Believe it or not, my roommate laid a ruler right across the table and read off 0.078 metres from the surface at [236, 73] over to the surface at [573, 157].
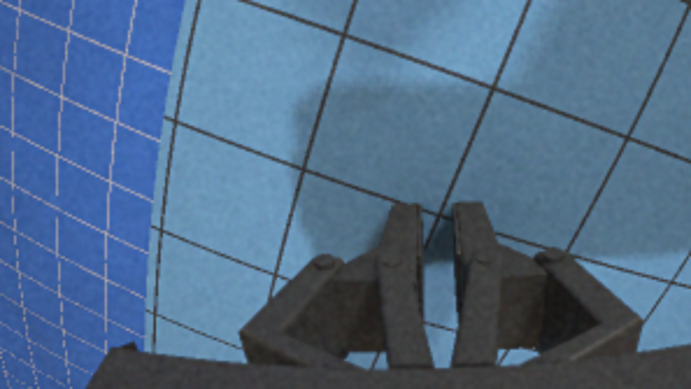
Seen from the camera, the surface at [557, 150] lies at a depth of 0.114 metres.
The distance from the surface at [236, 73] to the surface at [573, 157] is 0.078 metres.
